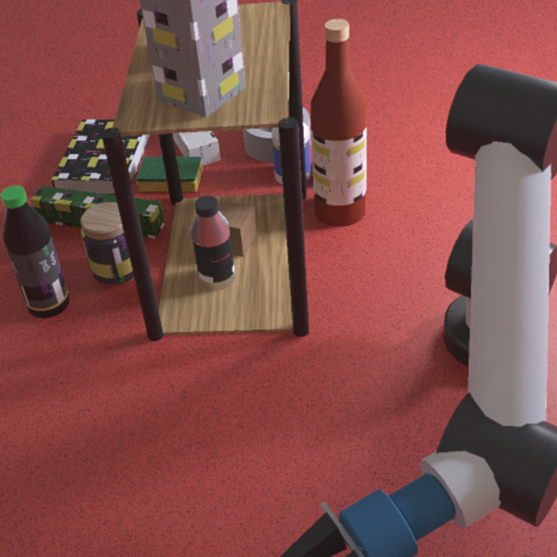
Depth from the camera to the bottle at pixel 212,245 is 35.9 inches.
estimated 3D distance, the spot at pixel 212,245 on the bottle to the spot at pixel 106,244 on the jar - 4.6 inches
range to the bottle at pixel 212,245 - 35.9 inches
